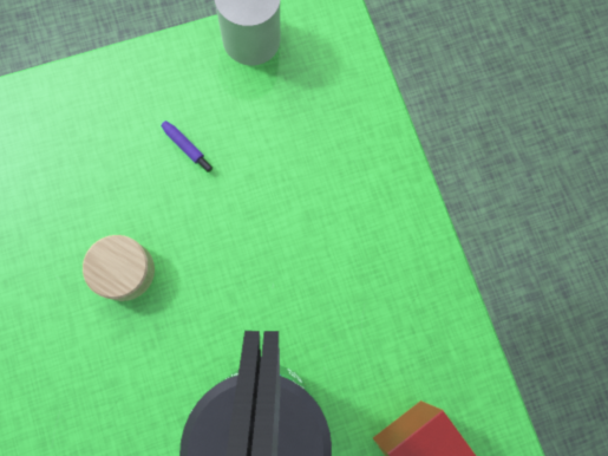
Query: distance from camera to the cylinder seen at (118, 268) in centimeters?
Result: 34.3 centimeters
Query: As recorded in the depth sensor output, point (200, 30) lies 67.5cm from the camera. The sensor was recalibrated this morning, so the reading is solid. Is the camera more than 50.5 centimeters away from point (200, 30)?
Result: yes
